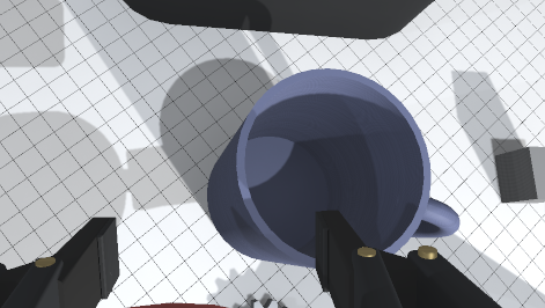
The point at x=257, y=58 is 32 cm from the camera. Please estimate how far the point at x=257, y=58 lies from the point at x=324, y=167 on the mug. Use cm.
8.5cm.
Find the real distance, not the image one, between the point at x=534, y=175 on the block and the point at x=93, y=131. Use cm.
27.4cm.
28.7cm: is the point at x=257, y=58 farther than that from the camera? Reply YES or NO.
YES.
